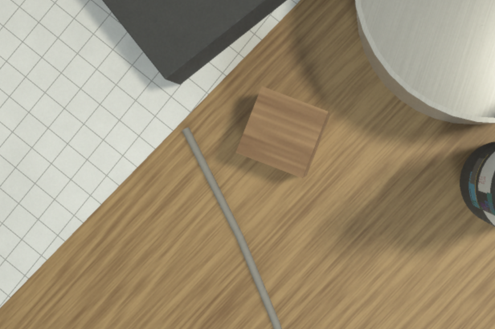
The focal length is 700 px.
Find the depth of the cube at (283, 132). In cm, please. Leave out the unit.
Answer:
45.9
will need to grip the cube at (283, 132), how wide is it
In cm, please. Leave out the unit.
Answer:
4.8
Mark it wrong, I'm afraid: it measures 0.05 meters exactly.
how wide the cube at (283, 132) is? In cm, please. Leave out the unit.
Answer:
5
